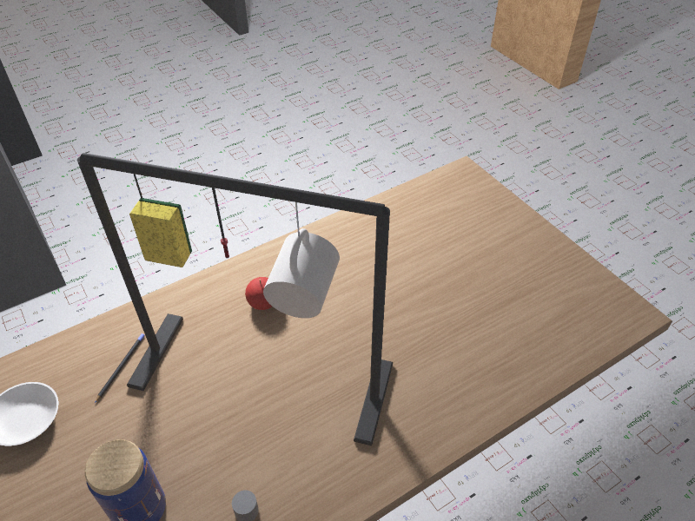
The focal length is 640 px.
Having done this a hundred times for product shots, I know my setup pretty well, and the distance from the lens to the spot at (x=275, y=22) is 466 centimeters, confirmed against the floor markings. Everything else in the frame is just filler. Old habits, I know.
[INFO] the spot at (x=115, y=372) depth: 149 centimeters
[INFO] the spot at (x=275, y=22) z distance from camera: 466 centimeters
